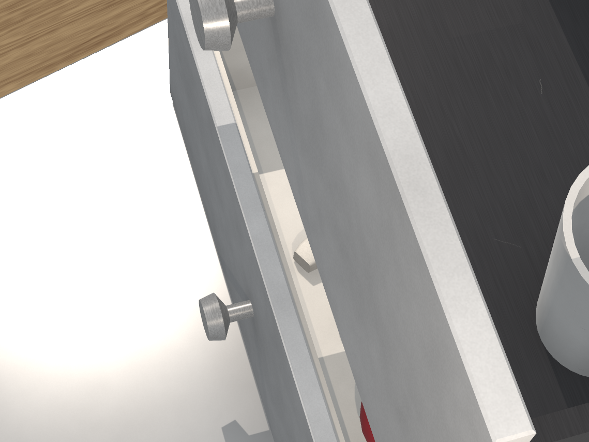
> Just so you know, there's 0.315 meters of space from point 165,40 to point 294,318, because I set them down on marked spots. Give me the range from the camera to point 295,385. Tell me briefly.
Point 295,385 is at a depth of 0.65 meters.
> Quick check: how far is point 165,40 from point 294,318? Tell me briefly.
From point 165,40 to point 294,318 it is 0.315 meters.
